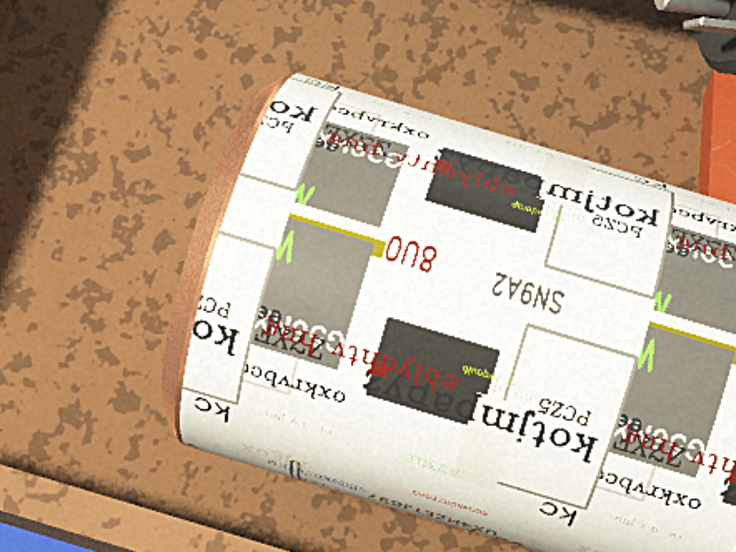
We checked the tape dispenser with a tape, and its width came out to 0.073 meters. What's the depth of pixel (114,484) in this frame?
0.338 meters
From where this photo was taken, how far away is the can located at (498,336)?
0.255 meters
